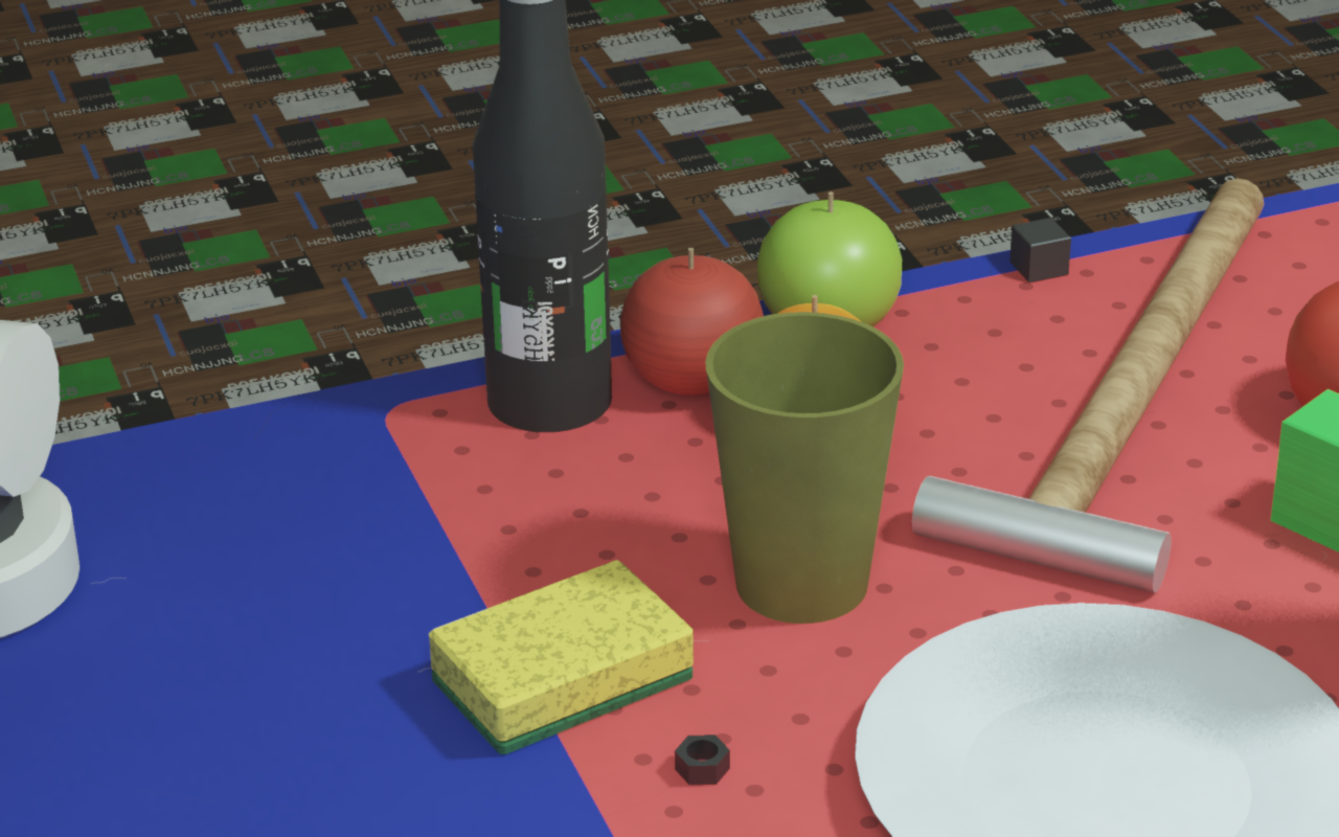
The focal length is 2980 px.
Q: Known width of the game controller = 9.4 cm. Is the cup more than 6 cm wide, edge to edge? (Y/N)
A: Y
